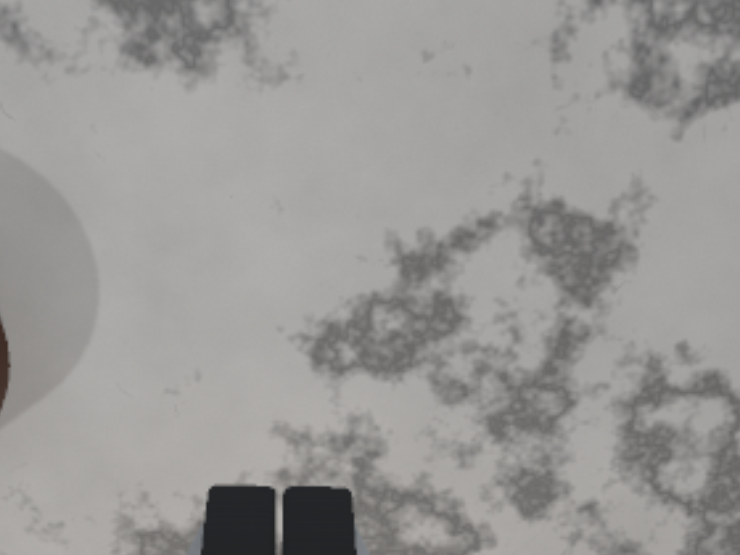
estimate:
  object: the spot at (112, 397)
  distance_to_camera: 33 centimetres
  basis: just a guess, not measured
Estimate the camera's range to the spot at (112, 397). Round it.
44 centimetres
